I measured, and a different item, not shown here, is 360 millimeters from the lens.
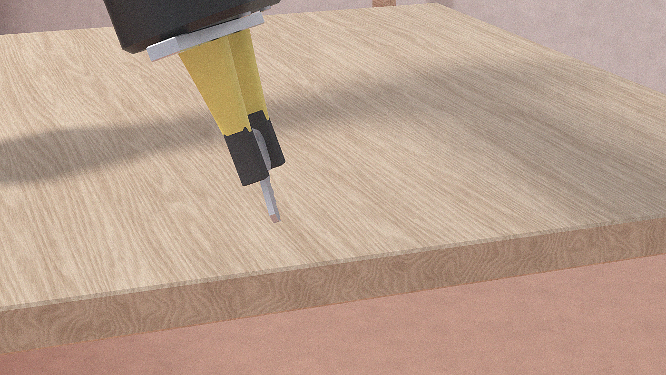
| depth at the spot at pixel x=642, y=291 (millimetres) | 2757 |
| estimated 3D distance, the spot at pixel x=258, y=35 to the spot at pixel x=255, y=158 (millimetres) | 879 |
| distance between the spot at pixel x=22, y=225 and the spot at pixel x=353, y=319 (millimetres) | 1852 |
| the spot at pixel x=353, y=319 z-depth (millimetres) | 2635 |
